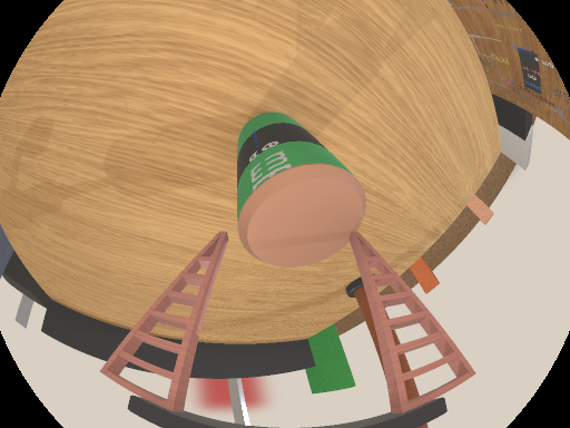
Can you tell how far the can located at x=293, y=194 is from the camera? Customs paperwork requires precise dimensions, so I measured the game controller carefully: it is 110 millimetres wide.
74 millimetres

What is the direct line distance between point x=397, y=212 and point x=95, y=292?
707 millimetres

